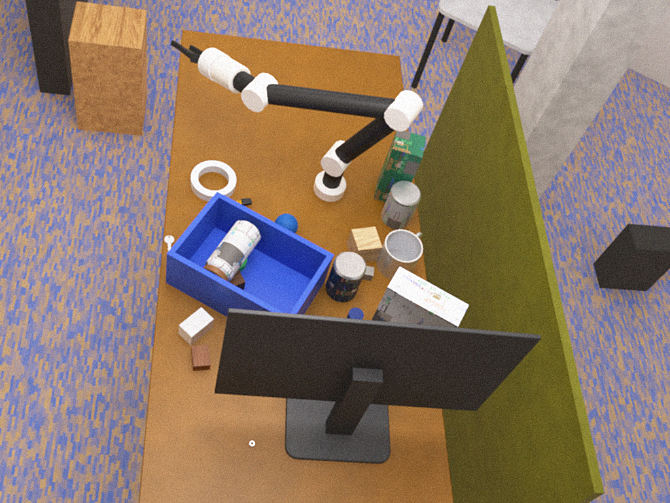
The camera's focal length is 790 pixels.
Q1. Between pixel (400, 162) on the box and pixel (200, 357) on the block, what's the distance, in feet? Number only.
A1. 2.1

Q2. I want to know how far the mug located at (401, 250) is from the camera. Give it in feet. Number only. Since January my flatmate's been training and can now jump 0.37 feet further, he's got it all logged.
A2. 6.3

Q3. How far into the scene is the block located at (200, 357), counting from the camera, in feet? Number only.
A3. 5.4

